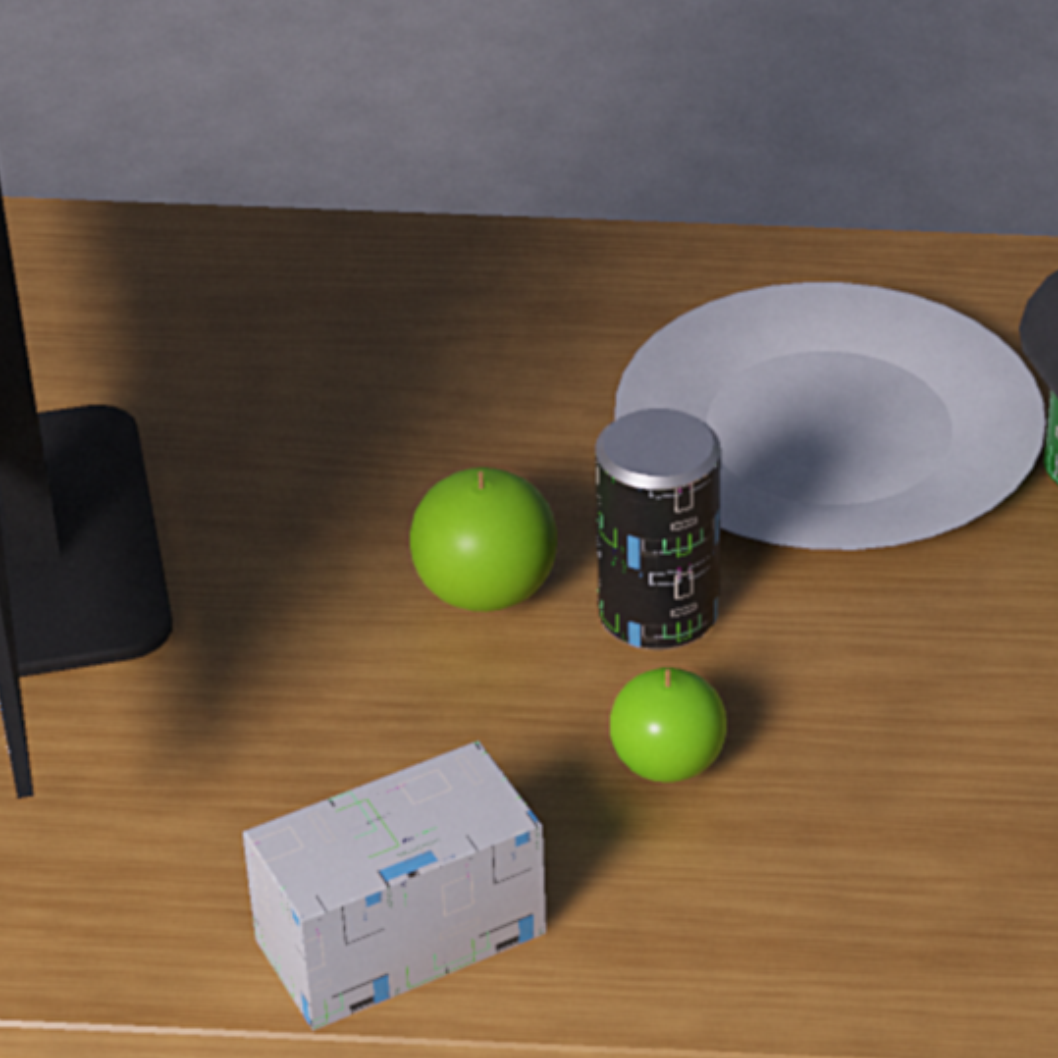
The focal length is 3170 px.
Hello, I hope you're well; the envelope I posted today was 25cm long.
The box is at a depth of 148cm.
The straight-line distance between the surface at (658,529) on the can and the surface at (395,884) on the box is 27cm.
